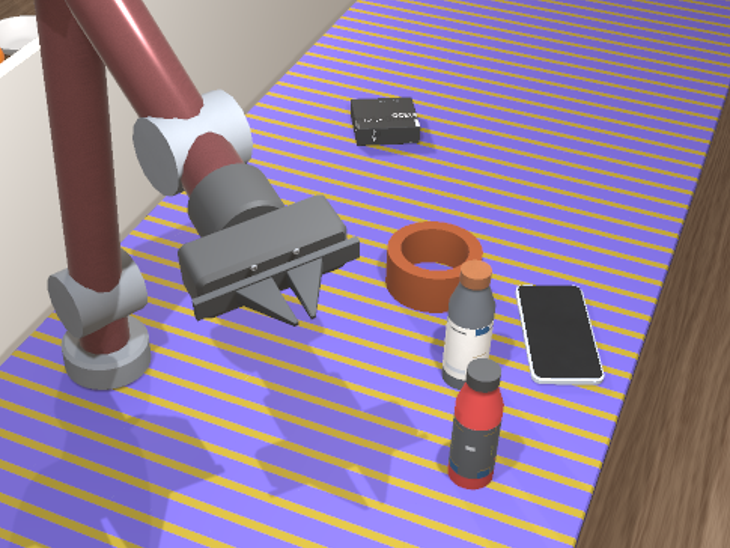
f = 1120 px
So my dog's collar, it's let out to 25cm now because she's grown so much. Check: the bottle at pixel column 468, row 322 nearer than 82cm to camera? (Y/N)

N.

